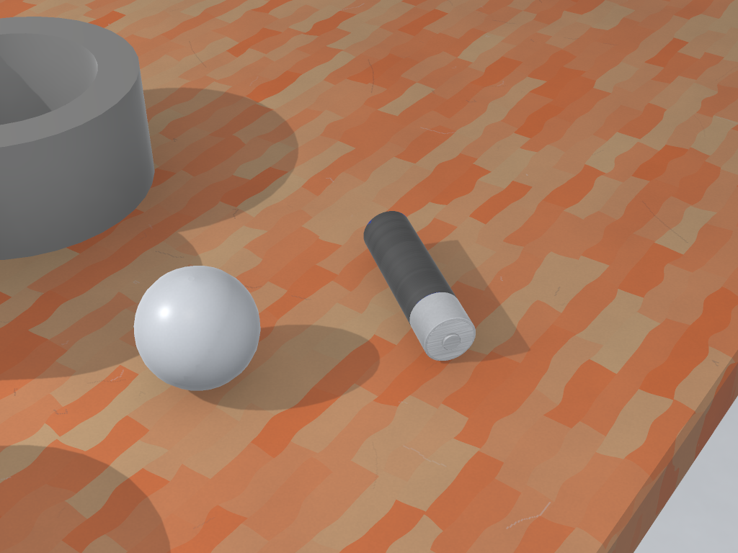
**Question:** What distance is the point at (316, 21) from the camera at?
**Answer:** 57.9 centimetres

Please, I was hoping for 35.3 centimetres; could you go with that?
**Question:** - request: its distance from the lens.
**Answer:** 57.9 centimetres

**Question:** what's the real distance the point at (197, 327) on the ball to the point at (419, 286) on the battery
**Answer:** 8 centimetres

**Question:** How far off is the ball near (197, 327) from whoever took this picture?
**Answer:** 33.7 centimetres

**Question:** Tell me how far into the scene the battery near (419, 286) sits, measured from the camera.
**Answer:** 37.7 centimetres

